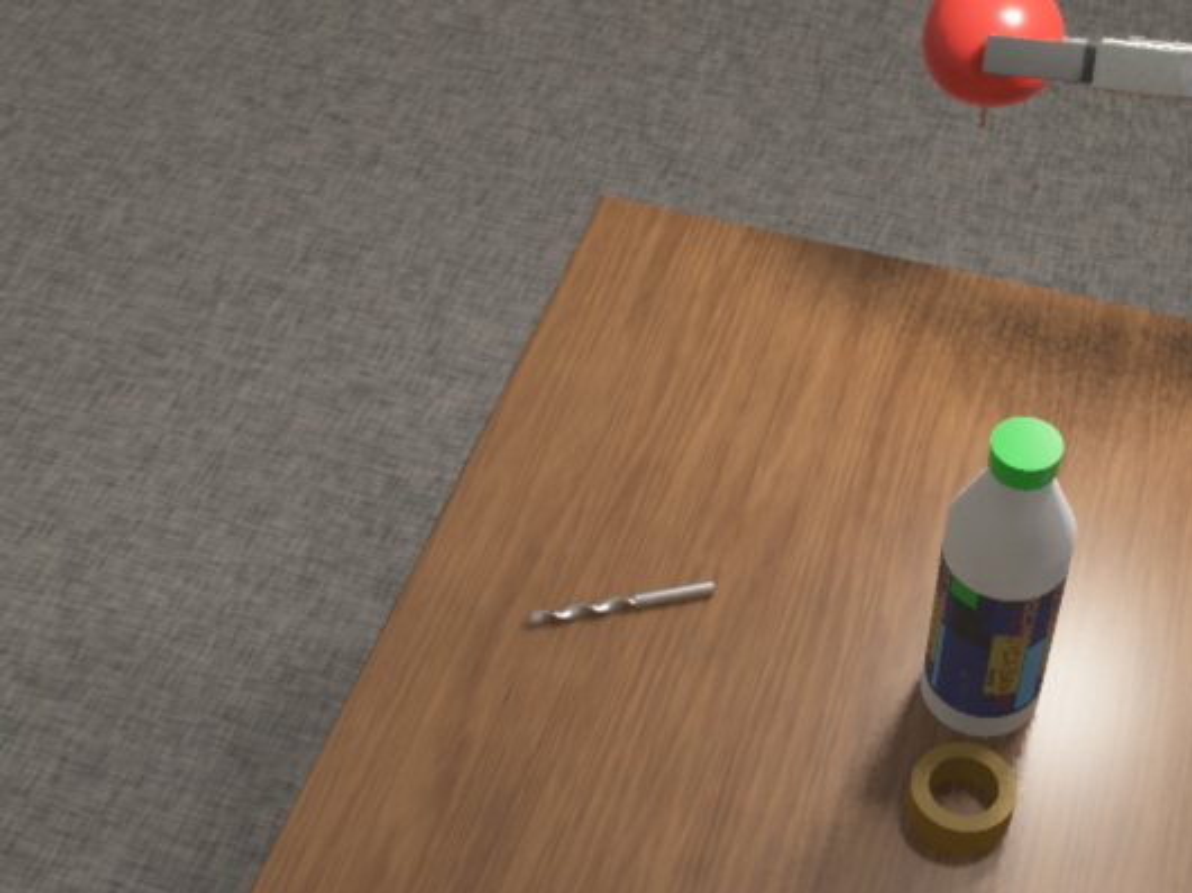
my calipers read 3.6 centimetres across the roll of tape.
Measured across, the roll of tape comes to 3.6 centimetres.
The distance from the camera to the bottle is 69.1 centimetres.
